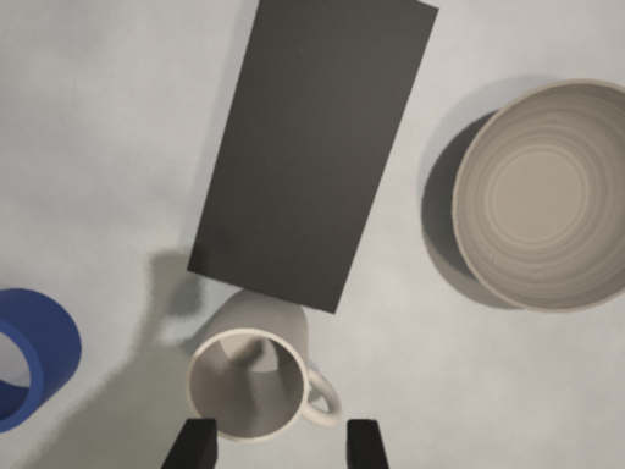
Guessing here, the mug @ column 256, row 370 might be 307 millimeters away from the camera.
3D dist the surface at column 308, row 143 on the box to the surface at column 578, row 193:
213 millimeters
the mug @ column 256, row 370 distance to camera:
325 millimeters
